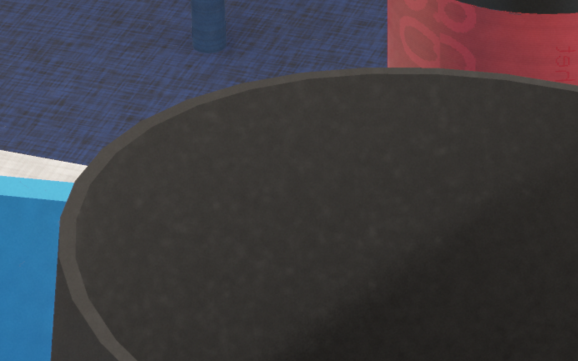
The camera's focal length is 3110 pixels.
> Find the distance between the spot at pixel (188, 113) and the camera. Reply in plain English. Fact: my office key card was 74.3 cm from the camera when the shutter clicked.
Maybe 61.9 cm.
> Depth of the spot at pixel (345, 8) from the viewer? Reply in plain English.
The depth is 258.4 cm.
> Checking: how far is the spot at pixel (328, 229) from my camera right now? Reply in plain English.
About 65.6 cm.
